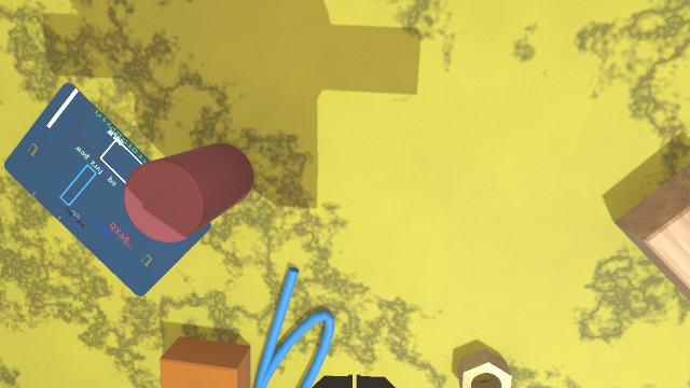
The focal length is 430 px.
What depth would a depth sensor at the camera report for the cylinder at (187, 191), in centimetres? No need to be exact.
13 centimeters
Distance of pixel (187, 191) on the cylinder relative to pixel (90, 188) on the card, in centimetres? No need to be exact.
9 centimeters
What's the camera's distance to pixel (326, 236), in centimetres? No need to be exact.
18 centimeters
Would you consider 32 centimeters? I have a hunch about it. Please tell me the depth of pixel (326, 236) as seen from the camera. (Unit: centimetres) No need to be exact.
18 centimeters
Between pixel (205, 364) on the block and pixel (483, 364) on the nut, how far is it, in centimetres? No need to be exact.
12 centimeters
